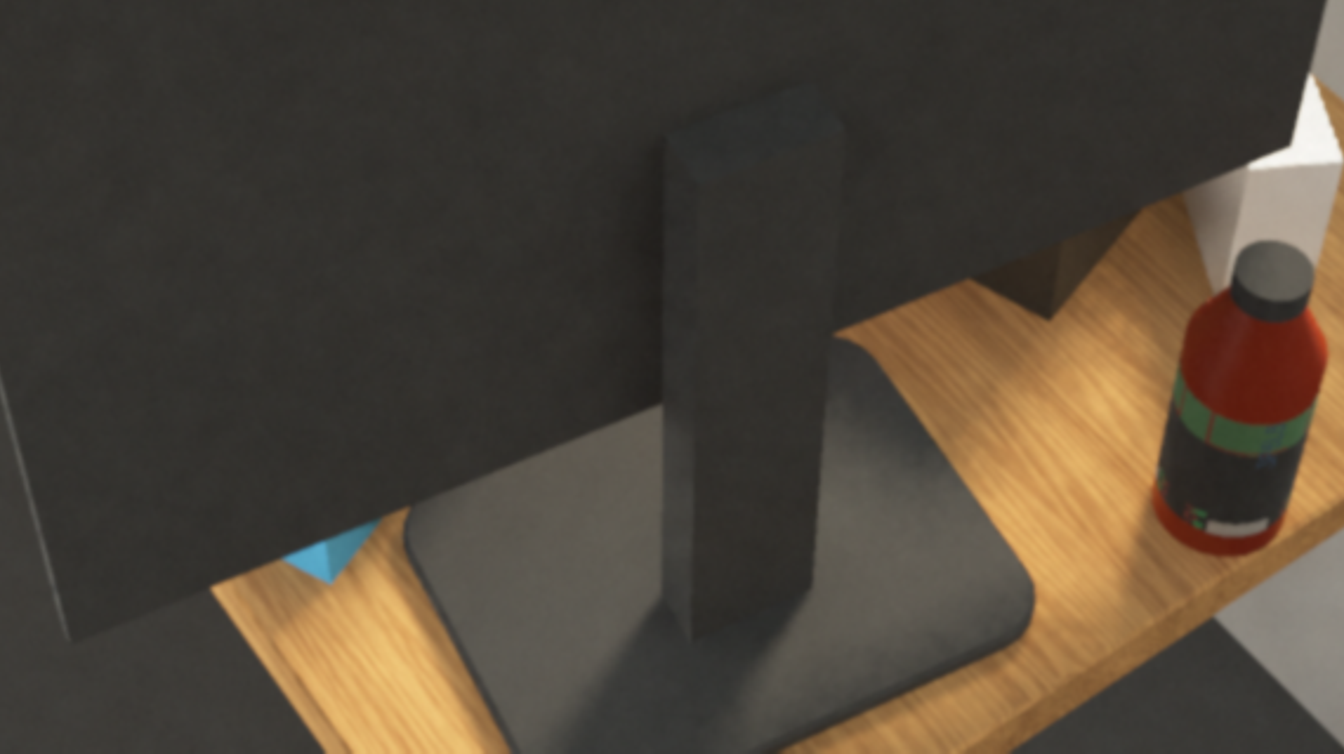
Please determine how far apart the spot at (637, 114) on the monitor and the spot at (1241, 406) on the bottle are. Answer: 0.303 m.
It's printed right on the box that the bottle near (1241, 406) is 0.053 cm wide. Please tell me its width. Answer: I think there's been a mix-up: it looks like 0.053 m, not 0.053 cm.
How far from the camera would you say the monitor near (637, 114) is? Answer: 0.928 m.
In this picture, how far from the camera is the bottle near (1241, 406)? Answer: 1.083 m.
